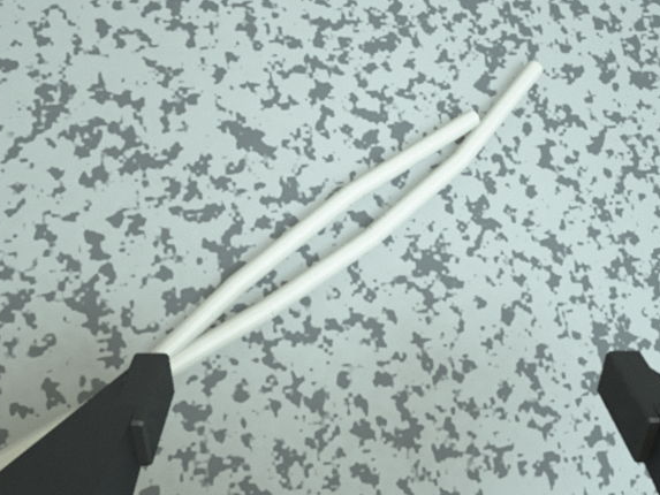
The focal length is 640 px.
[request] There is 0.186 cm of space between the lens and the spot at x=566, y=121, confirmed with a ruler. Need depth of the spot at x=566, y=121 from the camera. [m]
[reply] About 0.186 meters, going by the photo. Is 0.186 cm a typo?
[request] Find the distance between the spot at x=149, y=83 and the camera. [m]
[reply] 0.168 meters
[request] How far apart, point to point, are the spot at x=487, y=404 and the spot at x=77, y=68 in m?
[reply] 0.136 meters
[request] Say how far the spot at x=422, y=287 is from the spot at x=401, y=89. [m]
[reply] 0.056 meters
